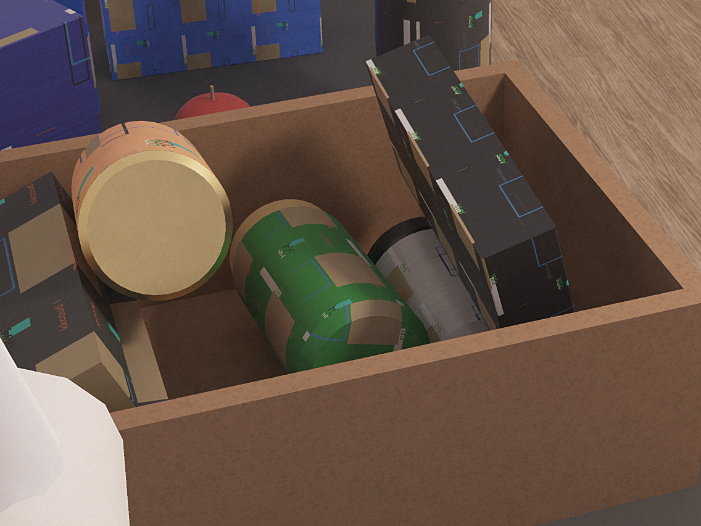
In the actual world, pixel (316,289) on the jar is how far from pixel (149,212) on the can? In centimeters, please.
10.1 centimetres
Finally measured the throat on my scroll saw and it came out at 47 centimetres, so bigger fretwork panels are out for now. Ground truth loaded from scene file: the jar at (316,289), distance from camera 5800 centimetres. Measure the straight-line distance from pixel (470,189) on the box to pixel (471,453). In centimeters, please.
12.7 centimetres
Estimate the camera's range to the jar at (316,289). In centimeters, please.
About 78 centimetres, going by the photo. Is 5800 centimetres a typo?
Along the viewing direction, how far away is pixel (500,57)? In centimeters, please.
282.1 centimetres
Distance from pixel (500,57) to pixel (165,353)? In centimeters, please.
201.3 centimetres
